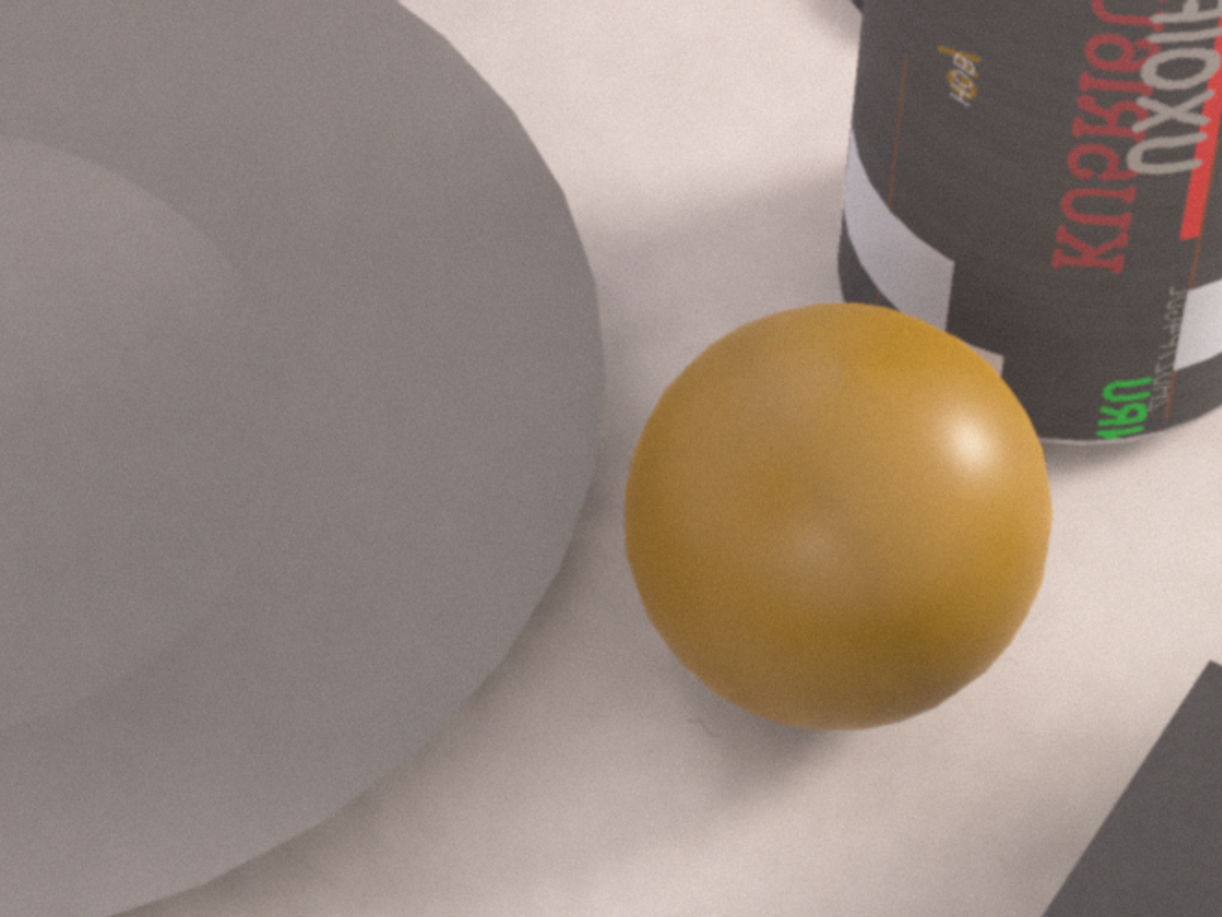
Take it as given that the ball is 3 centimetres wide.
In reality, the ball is 3 centimetres wide.
